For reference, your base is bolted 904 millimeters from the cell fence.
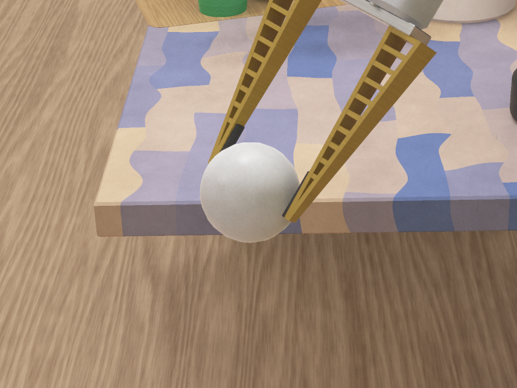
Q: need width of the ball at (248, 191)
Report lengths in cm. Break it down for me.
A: Distance from the camera ≈ 64.8 cm
Edge pixels: (201, 181), (290, 201)
Apparent span = √((290 - 201)² + (201 - 181)²) = 91 px
Focal length ≈ 1180 px
Actual span = distance from the camera · apparent span / focal length = 64.8 · 91 / 1180 = 5.0 cm
